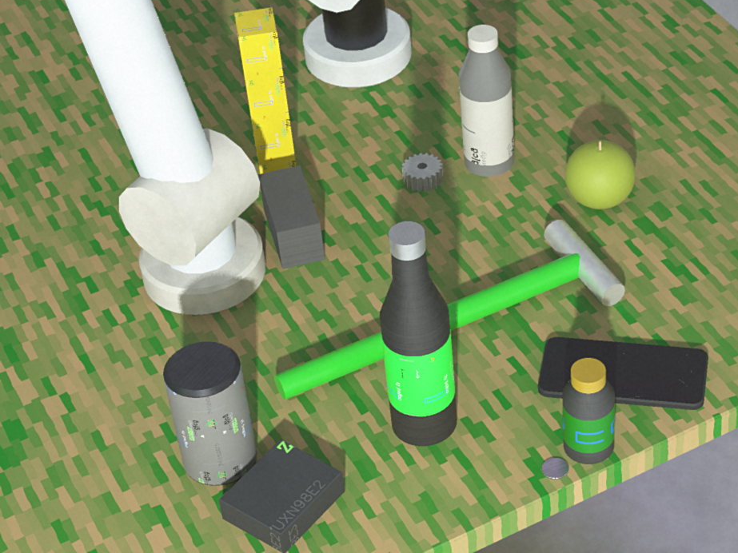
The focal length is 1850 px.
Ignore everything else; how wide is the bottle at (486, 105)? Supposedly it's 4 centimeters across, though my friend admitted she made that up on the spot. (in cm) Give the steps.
Distance ≈ 188.9 cm
Edges: (461, 102), (511, 99)
Span in pixels = √((511 - 461)² + (102 - 99)²) = 50 px
Real span = distance · span in pixels / focal length = 188.9 · 50 / 1850 = 5.1 cm
